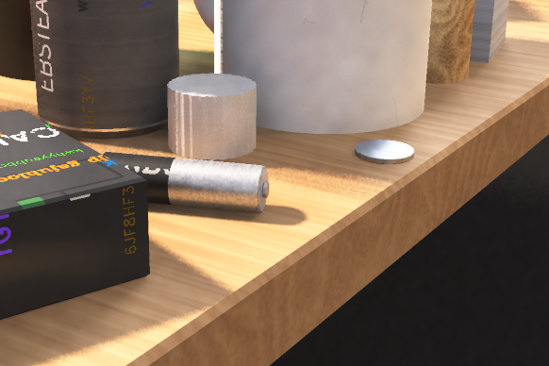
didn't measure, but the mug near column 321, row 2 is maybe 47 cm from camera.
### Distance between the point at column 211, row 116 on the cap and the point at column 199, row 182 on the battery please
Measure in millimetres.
48 millimetres.

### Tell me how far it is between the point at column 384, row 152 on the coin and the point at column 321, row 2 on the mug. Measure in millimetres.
58 millimetres.

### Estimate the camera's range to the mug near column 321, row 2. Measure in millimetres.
353 millimetres.

